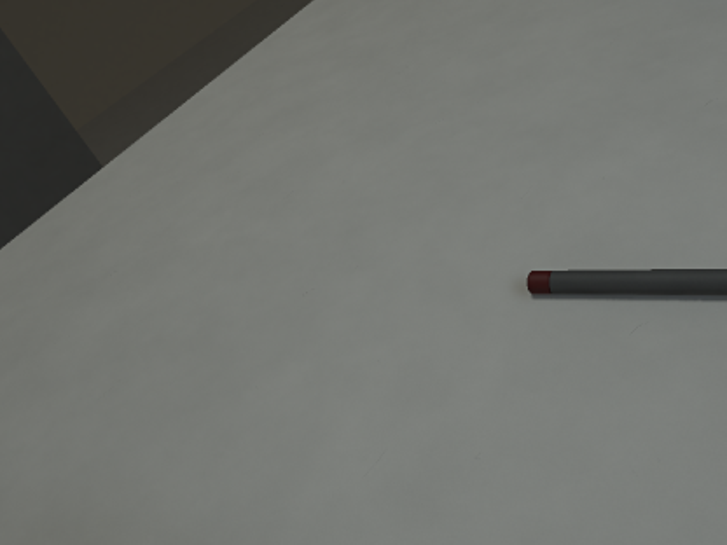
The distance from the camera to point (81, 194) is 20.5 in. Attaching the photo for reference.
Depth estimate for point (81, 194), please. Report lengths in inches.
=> 20.5 in
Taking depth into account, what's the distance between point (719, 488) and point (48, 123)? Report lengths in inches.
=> 63.5 in
